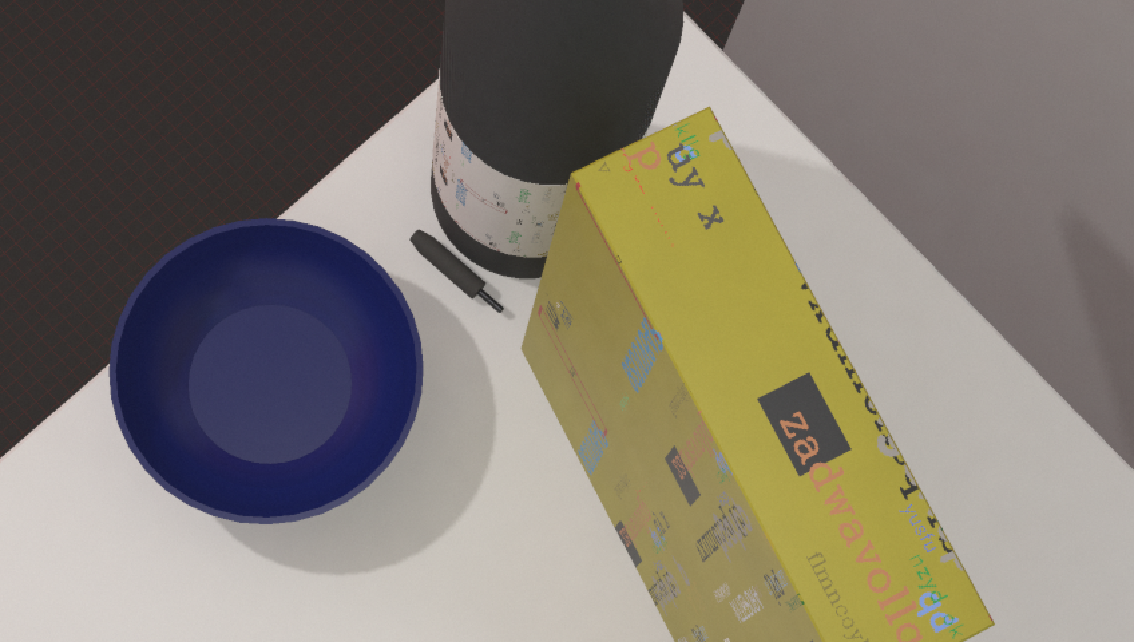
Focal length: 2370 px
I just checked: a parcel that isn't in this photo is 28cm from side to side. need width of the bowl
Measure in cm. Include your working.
Depth ≈ 103.3 cm
Opposite edges: (126, 441), (405, 301)
Size in the image = √((405 - 126)² + (441 - 301)²) = 312 px
Real size = depth · size in the image / focal length = 103.3 · 312 / 2370 = 13.6 cm
